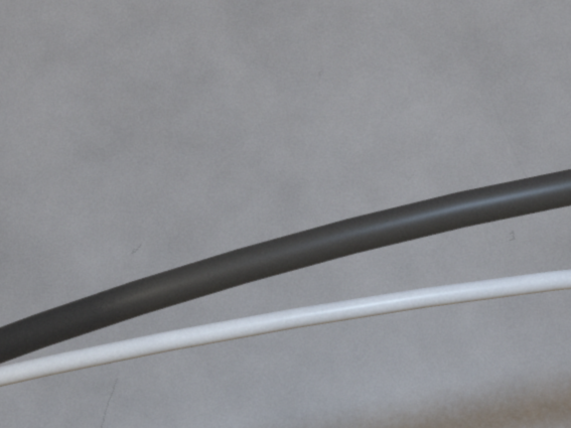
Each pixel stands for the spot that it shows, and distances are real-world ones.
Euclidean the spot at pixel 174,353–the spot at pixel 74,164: 0.085 m
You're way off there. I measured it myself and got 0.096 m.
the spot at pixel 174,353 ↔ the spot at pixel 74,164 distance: 0.096 m
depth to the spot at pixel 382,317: 0.951 m
